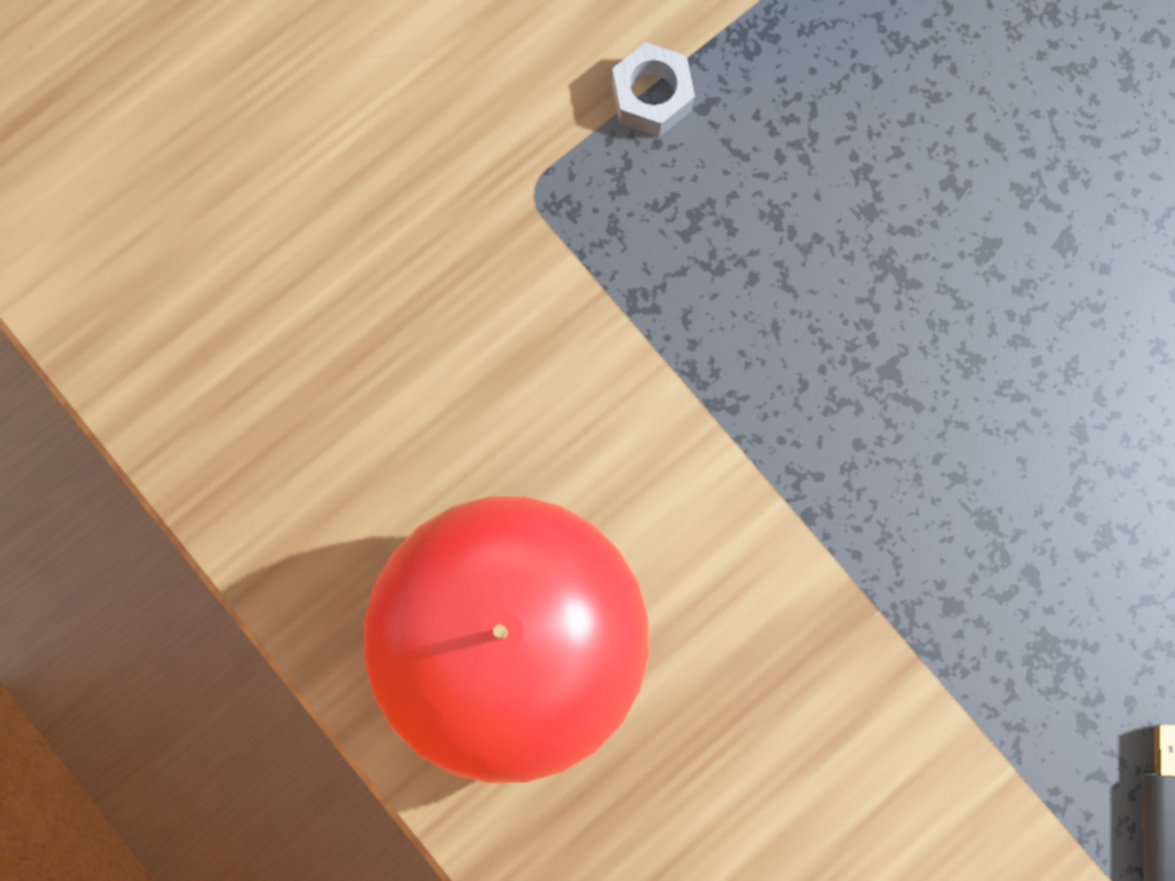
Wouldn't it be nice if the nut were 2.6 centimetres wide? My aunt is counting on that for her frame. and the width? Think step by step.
Depth: about 39.1 cm
Edge pixels: (614, 97), (690, 81)
Span in pixels = sqrt((690 - 614)^2 + (97 - 81)^2) = 78 px
Focal length: about 1520 px
Actual span = depth * span in pixels / focal length = 39.1 * 78 / 1520 = 2.0 cm
